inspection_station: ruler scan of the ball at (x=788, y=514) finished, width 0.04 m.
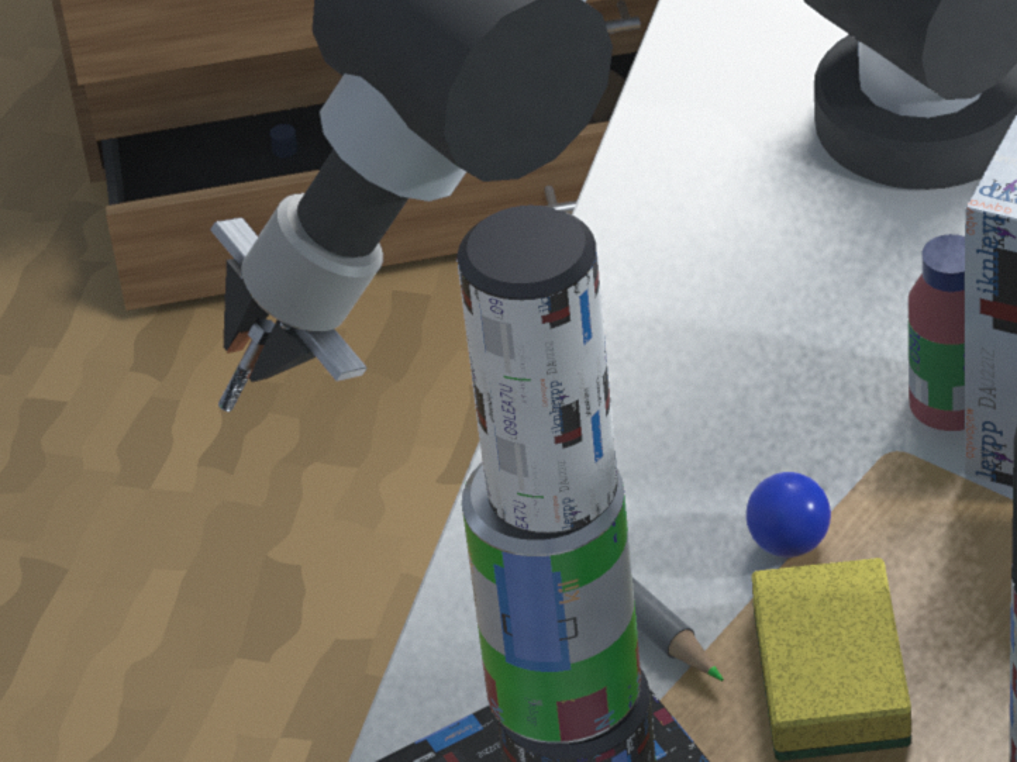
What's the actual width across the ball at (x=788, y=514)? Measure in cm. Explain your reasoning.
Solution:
True size ≈ 4.0 cm (as stated)
No estimate is needed, so the answer is 4.0 cm.
